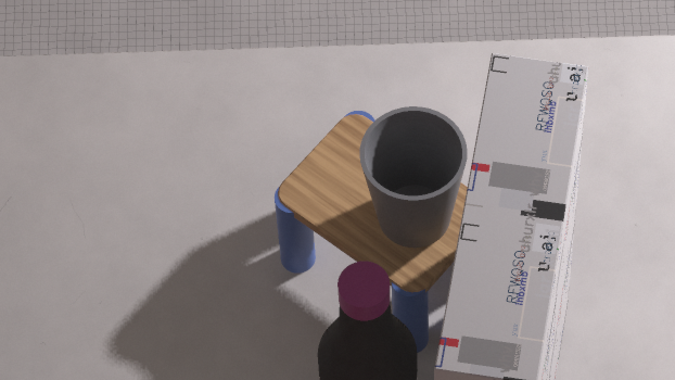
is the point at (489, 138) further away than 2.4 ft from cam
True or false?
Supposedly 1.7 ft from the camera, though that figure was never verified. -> True.
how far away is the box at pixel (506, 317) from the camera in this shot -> 5.1 ft.
